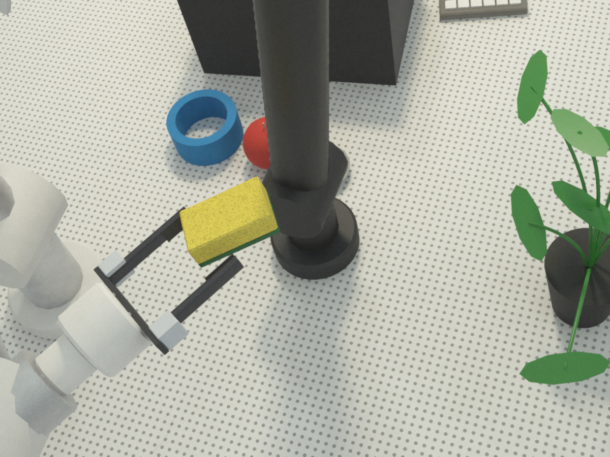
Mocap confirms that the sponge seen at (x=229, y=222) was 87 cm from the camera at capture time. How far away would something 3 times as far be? 261 cm
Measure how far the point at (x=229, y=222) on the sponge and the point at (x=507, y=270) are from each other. Approximately 41.6 cm
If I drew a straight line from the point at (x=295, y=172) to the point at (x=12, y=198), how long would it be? Approximately 32.9 cm
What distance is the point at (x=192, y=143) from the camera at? Approximately 123.6 cm
